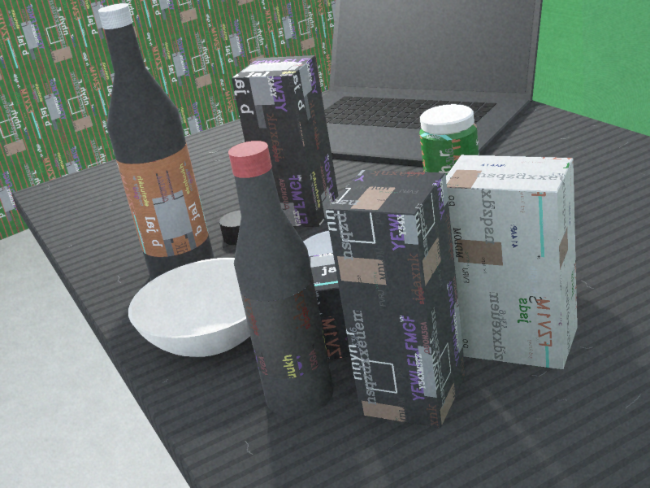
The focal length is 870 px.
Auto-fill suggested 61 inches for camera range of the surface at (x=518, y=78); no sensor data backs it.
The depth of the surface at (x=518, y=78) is 50.4 inches.
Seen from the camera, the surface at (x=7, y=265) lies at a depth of 127.6 inches.
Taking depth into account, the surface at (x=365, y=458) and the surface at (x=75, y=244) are 22.7 inches apart.
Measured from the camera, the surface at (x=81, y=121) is 138.6 inches away.
